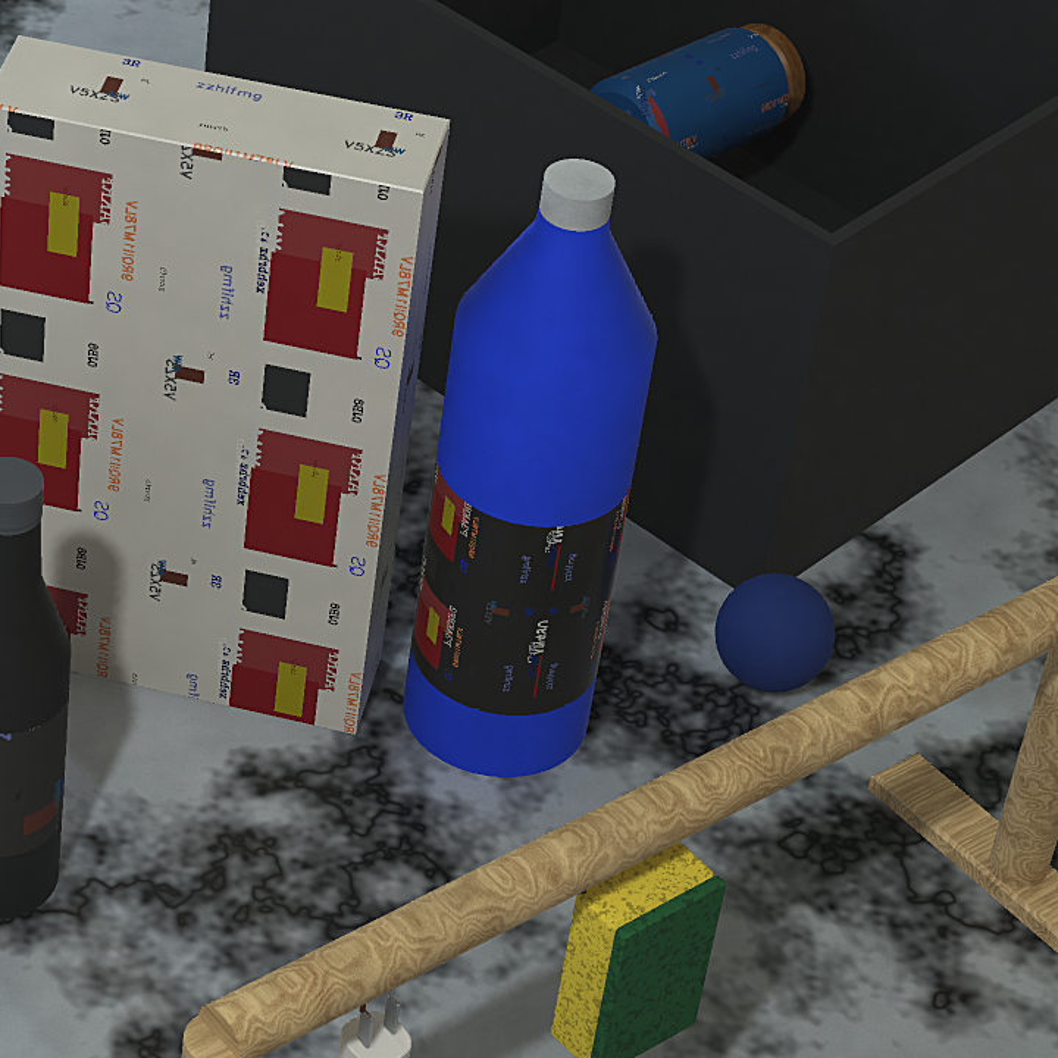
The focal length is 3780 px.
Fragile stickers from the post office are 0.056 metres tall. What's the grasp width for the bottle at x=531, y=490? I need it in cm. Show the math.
Distance from the camera ≈ 166.7 cm
Opposite edges: (437, 451), (631, 483)
Apparent span = √((631 - 437)² + (483 - 451)²) = 197 px
Actual span = distance from the camera × apparent span / focal length = 166.7 × 197 / 3780 = 8.7 cm
